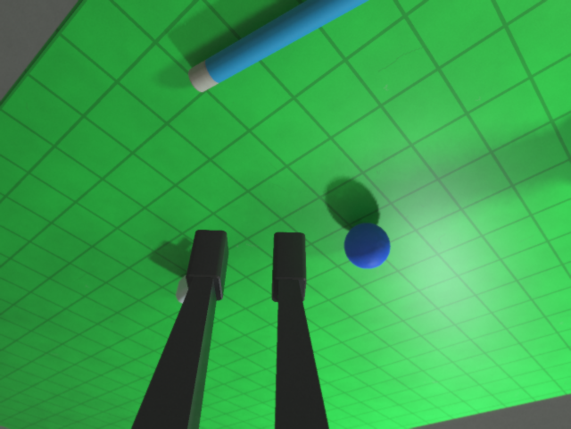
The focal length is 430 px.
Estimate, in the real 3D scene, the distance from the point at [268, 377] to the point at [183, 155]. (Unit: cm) 40.3 centimeters
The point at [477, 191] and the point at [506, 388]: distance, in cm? 40.6 centimeters
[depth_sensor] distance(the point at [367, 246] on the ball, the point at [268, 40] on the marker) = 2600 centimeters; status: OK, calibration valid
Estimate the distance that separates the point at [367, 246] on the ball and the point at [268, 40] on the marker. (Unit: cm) About 18.1 centimeters, going by the photo. Is 2600 centimeters a typo?
